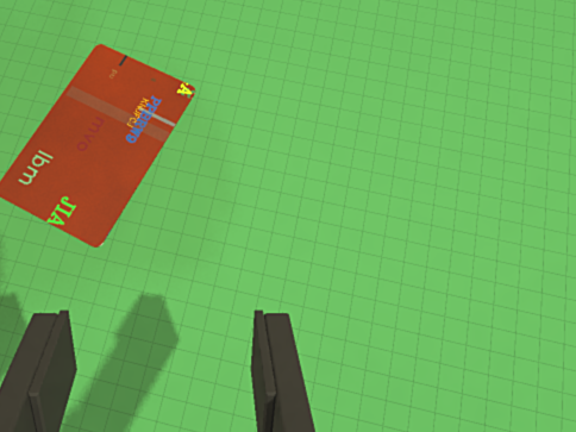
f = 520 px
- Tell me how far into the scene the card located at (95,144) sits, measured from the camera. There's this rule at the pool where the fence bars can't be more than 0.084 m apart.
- Around 0.221 m.
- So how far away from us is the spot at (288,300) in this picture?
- Around 0.212 m.
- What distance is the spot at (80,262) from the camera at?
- Around 0.205 m.
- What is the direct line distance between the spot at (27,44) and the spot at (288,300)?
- Around 0.17 m.
